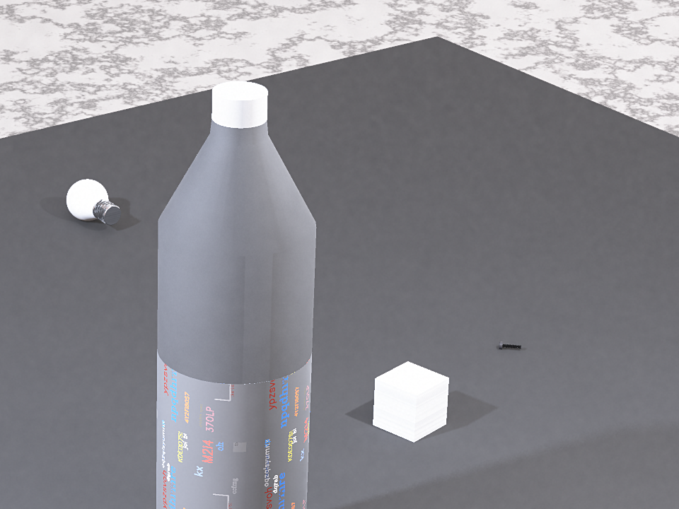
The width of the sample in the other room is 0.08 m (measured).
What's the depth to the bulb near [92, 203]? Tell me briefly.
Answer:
Seen from the camera, the bulb near [92, 203] lies at a depth of 1.88 m.
